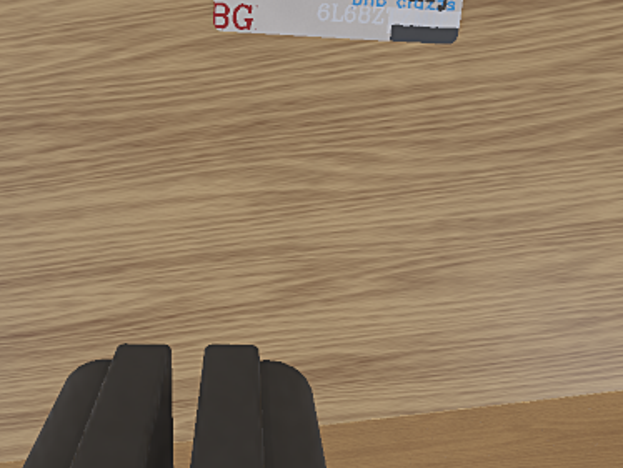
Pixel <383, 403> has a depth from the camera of 26 cm.
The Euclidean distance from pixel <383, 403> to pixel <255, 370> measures 20.5 cm.
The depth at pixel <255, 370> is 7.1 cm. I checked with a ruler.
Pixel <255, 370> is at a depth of 7.1 cm.
